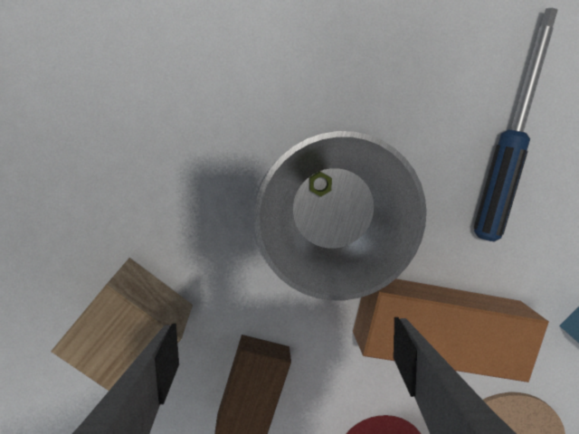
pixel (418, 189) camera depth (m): 0.272
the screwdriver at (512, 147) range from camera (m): 0.286
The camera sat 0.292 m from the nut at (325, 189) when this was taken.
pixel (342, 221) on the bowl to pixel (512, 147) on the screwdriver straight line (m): 0.108
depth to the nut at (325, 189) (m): 0.292
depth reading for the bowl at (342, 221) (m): 0.302
